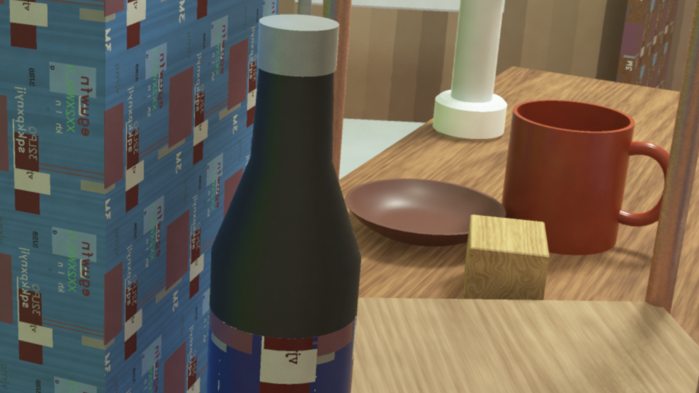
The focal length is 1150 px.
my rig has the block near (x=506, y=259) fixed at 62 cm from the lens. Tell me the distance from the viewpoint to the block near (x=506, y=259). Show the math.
Depth = 62.0 cm (given)
So the depth is 62.0 cm.
